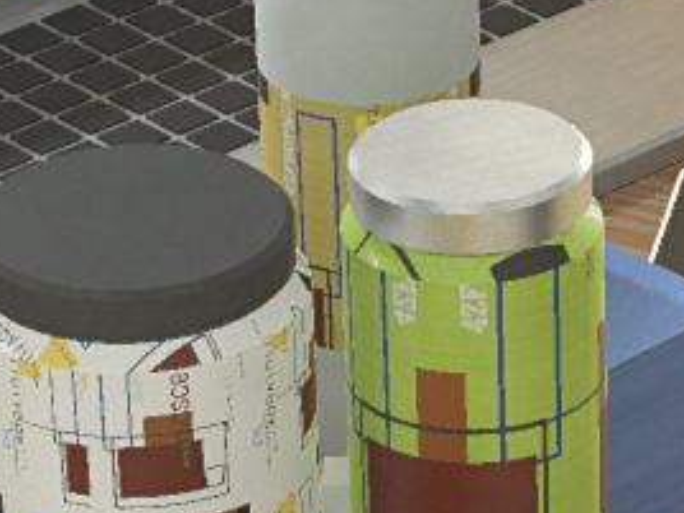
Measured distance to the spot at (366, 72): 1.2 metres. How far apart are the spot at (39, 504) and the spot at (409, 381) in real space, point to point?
0.08 metres

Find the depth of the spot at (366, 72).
1.2 metres

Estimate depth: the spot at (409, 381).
1.12 metres

